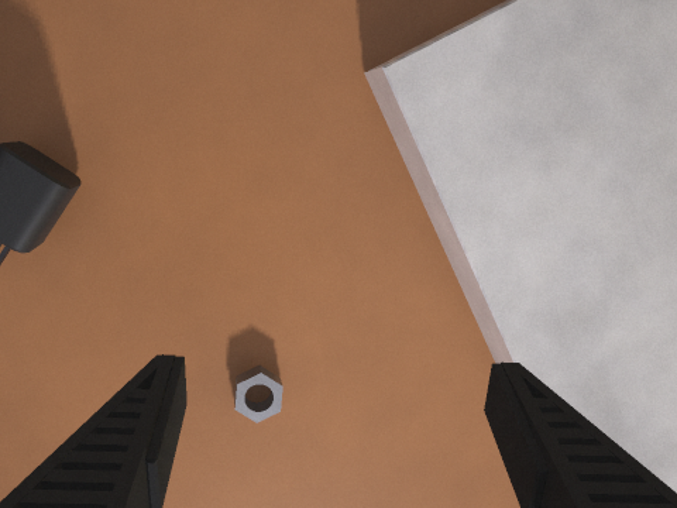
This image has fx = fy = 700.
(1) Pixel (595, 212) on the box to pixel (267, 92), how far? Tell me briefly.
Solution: I'd say 138 mm.
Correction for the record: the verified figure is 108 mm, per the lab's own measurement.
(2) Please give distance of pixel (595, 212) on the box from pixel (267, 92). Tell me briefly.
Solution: It's 108 mm, as stated.
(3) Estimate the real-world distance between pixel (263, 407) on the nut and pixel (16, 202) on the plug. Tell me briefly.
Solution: 102 mm
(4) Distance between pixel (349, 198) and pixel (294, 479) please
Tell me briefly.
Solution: Straight line: 100 mm.
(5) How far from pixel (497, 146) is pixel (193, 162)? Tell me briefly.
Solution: Straight line: 93 mm.
